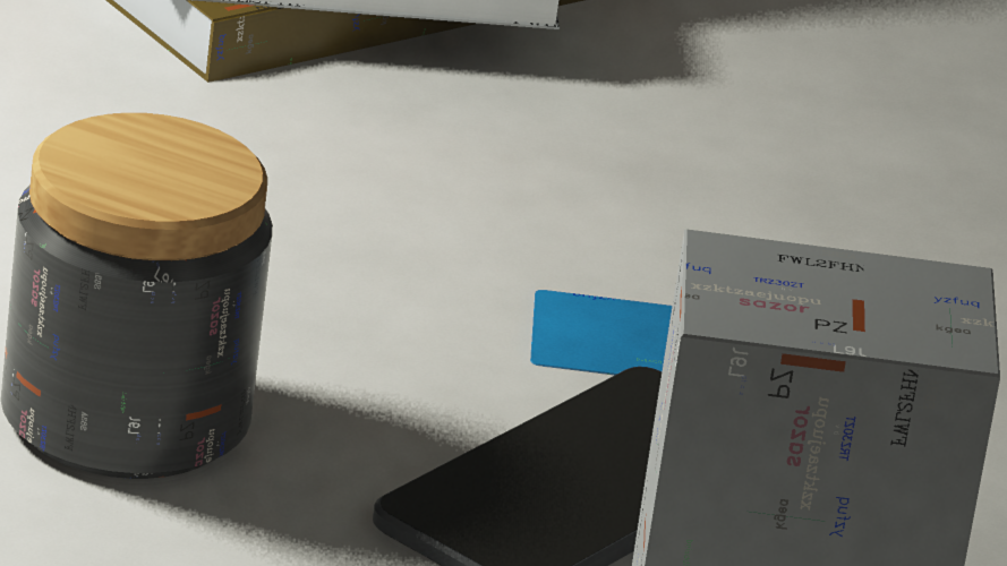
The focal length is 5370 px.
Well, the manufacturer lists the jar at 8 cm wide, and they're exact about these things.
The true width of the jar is 8 cm.
